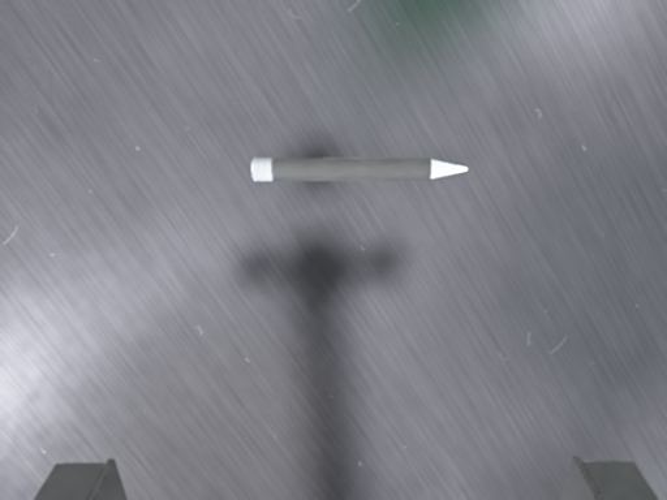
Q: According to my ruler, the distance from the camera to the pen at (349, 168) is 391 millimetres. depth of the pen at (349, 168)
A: 391 millimetres.
